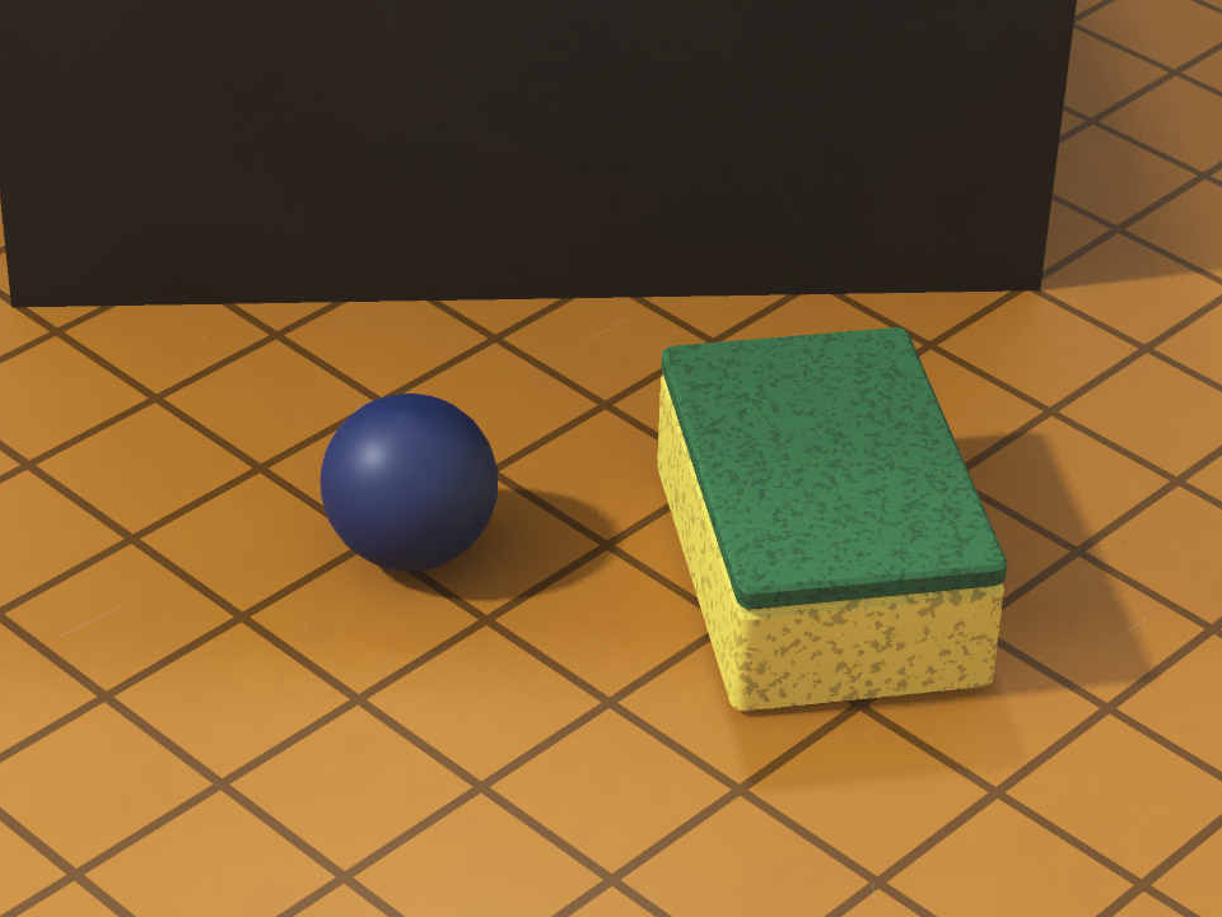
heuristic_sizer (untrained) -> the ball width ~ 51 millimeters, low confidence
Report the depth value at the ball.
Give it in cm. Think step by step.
True span ≈ 3.9 cm
Edges: (321, 482), (497, 482)
Span in the image = 497 - 321 = 176 px
Focal length ≈ 3310 px
Depth = focal length * true span / span in the image = 3310 * 3.9 / 176 = 73.3 cm
